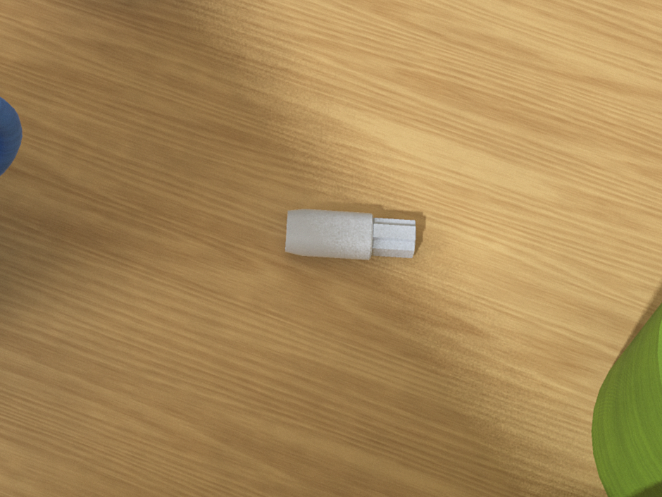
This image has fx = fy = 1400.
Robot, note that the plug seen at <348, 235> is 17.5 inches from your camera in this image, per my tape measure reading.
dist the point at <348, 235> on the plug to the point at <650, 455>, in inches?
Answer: 4.7 inches.
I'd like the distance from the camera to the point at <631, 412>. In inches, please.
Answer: 15.4 inches.
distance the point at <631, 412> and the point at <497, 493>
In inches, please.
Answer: 2.2 inches.
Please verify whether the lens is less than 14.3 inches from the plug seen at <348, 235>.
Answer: No.
